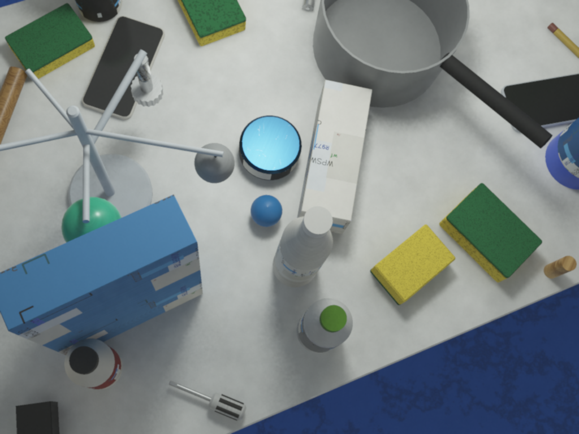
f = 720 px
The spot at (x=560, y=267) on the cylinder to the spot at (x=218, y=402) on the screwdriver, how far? about 478 millimeters
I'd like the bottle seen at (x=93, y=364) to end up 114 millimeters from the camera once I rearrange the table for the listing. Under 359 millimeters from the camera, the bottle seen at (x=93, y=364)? no
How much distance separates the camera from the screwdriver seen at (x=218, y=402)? about 893 millimeters
